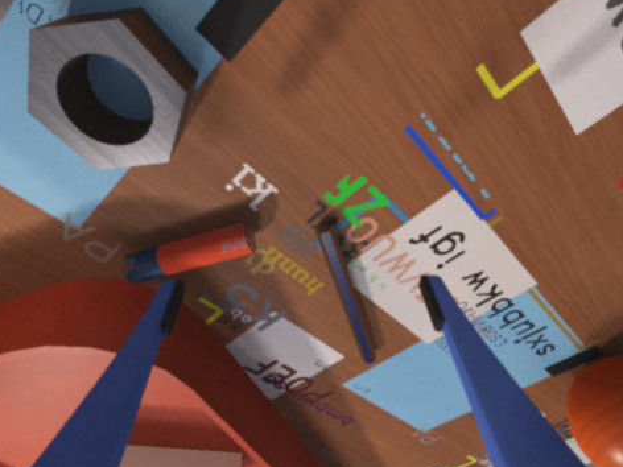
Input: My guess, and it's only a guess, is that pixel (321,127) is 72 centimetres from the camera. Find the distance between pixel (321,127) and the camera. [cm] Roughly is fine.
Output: 11 centimetres
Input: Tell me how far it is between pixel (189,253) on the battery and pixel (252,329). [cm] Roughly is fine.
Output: 5 centimetres
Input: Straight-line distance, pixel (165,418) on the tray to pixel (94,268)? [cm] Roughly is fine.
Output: 10 centimetres
